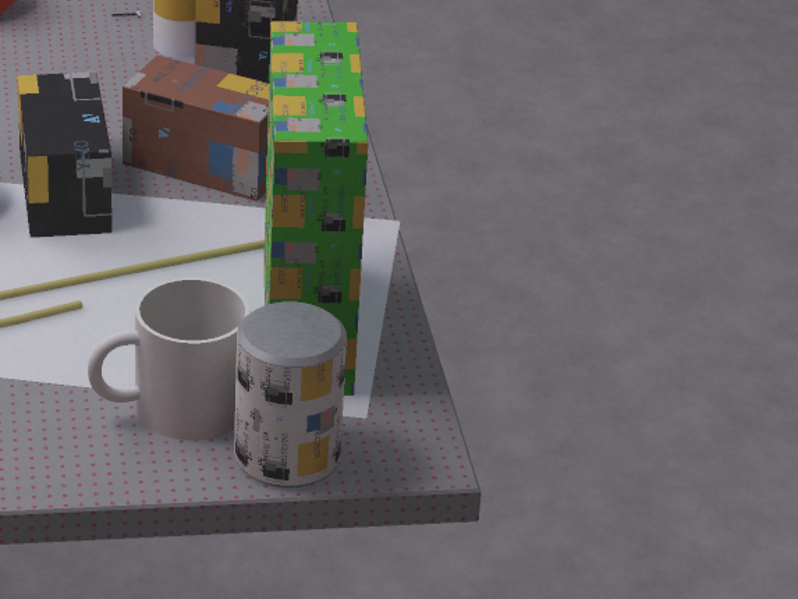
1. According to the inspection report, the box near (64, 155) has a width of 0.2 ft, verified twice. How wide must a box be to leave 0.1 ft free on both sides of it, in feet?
0.4 ft.
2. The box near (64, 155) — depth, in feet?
~5.5 ft.
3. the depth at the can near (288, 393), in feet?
~4.7 ft.
